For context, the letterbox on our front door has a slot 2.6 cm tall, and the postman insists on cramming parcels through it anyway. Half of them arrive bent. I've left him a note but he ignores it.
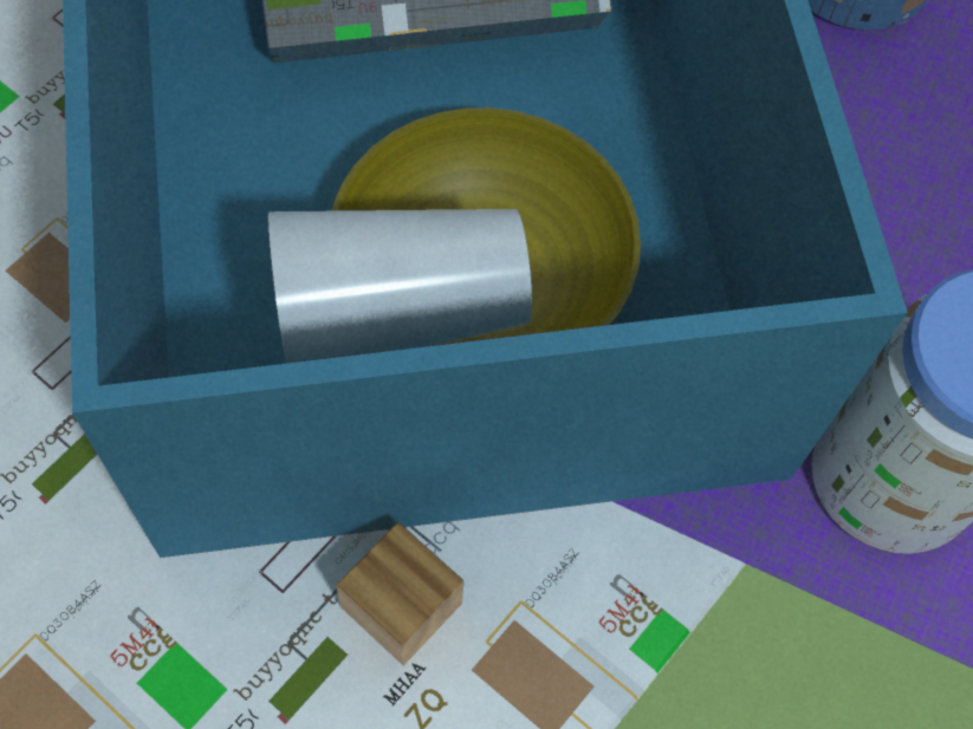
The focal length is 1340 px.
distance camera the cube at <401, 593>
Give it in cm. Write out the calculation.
Real span ≈ 4.5 cm
Edge pixels: (363, 557), (438, 627)
Apparent span = √((438 − 363)² + (627 − 557)²) = 103 px
Depth = focal length × real span / apparent span = 1340 × 4.5 / 103 = 58.5 cm
